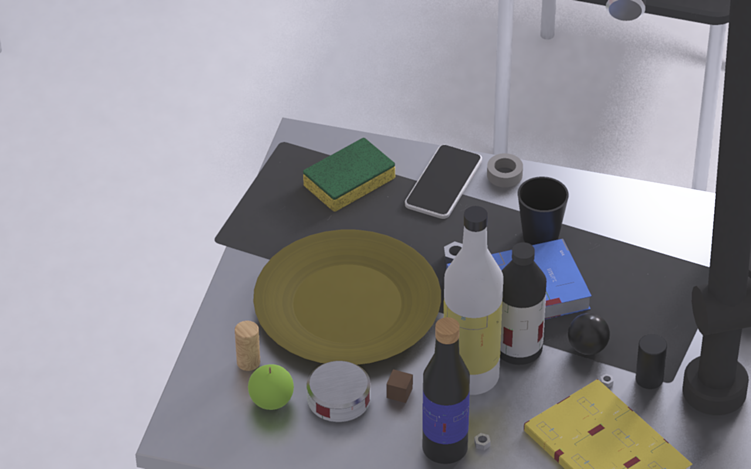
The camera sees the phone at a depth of 3.64 metres.
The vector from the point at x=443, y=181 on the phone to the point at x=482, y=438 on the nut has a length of 0.49 metres.
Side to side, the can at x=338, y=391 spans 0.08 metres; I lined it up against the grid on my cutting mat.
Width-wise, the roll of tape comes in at 0.05 metres.
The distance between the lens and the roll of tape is 3.47 metres.
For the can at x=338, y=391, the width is 0.08 metres.
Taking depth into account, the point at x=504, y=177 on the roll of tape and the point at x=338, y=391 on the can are 0.47 metres apart.
